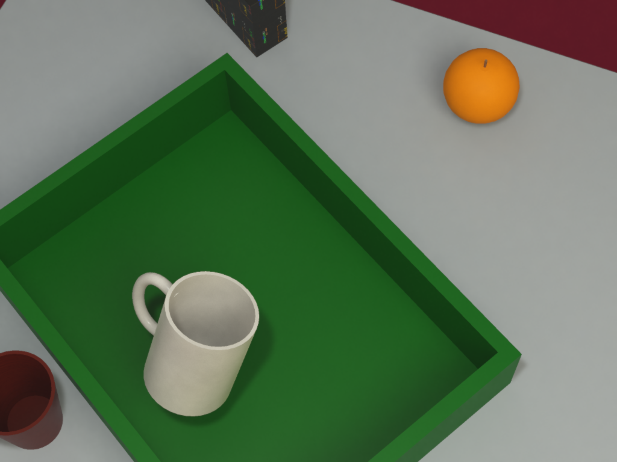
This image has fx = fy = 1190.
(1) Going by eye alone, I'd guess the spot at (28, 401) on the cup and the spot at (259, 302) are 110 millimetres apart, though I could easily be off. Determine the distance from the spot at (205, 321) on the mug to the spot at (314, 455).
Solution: 154 millimetres
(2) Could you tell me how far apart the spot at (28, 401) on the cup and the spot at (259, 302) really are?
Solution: 226 millimetres
